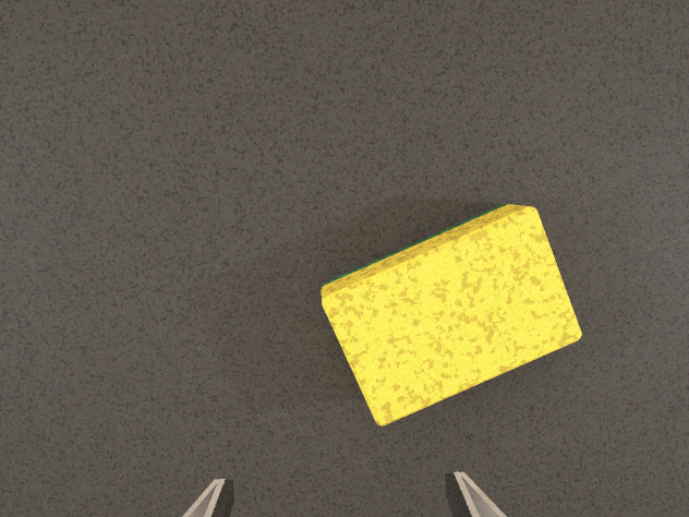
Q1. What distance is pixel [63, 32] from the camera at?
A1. approx. 0.243 metres

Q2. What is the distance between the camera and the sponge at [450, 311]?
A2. approx. 0.241 metres

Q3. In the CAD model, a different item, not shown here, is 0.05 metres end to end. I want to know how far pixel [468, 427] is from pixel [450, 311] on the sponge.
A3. approx. 0.091 metres

